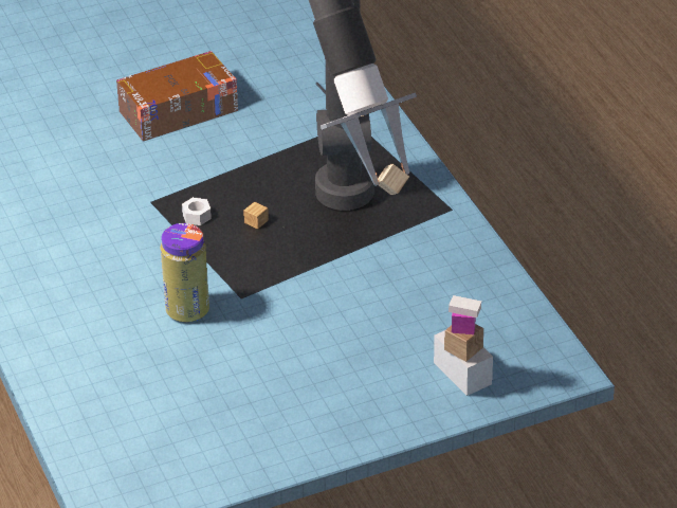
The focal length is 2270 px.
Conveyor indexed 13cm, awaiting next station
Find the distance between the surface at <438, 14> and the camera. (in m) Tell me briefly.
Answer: 5.54 m, roughly.
